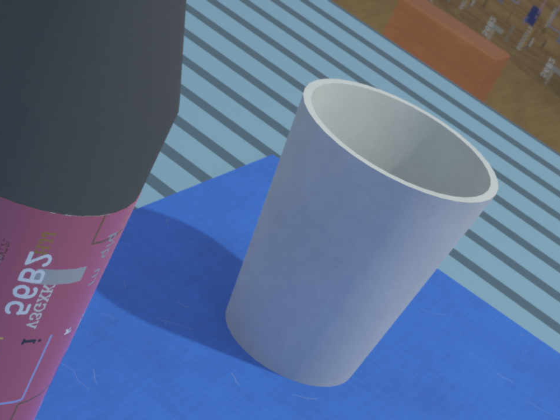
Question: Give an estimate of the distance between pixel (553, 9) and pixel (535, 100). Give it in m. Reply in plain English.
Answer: The vector from pixel (553, 9) to pixel (535, 100) has a length of 0.26 m.

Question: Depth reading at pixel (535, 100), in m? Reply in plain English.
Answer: The camera depth at pixel (535, 100) is 3.62 m.

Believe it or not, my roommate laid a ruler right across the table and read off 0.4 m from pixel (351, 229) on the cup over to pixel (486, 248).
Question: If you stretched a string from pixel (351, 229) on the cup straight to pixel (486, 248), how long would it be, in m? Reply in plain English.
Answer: The straight-line distance between pixel (351, 229) on the cup and pixel (486, 248) is 0.4 m.

